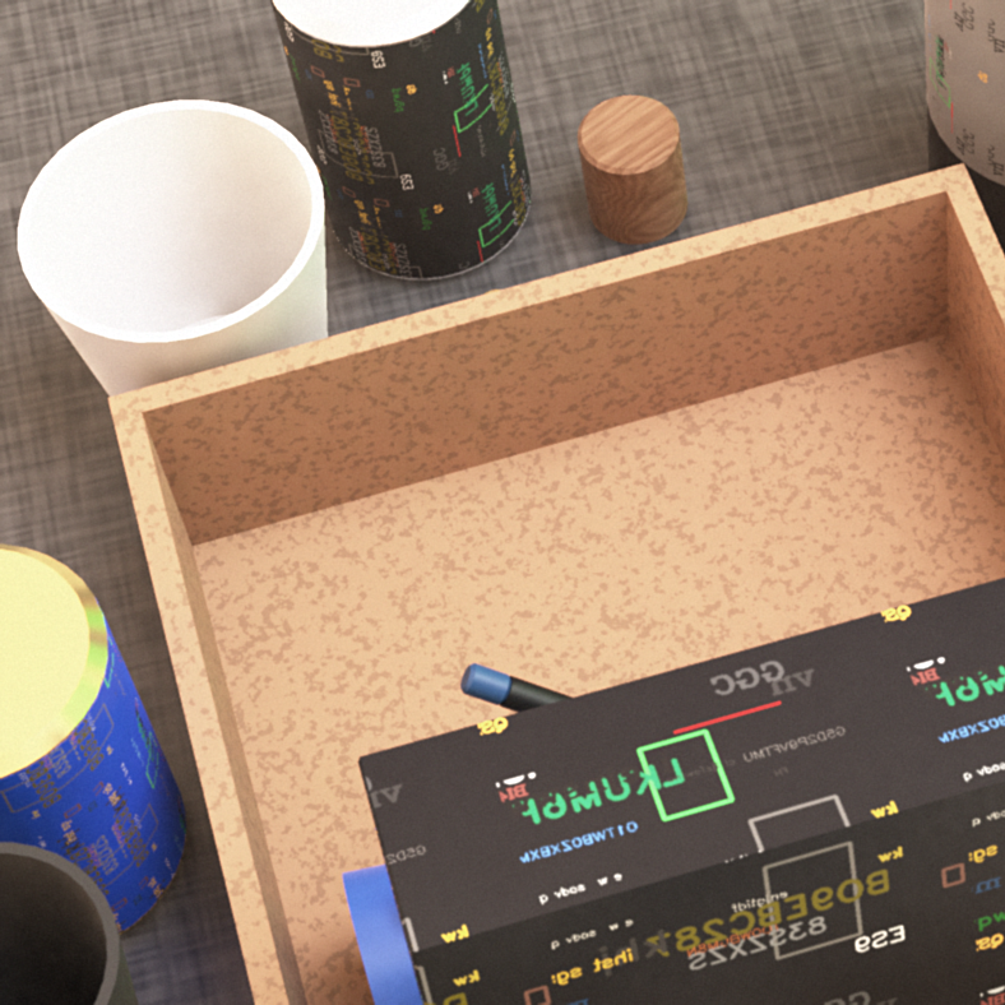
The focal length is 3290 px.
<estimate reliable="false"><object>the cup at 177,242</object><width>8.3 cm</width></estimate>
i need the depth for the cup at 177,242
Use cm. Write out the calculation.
Physical span ≈ 8.8 cm
Edges: (29, 278), (321, 198)
Span in pixels = √((321 − 29)² + (278 − 198)²) = 303 px
Distance = focal length × physical span ÷ span in pixels = 3290 × 8.8 ÷ 303 = 95.6 cm
